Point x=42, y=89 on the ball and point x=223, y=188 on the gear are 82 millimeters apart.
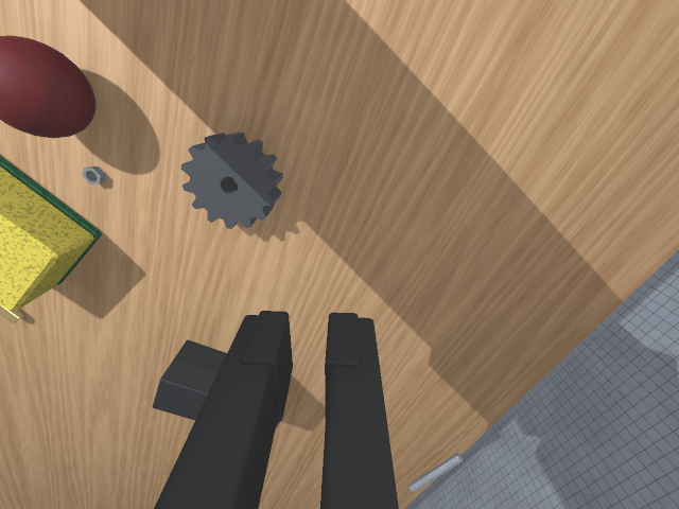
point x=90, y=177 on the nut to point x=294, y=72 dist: 140 millimeters
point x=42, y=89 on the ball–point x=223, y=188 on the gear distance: 82 millimeters
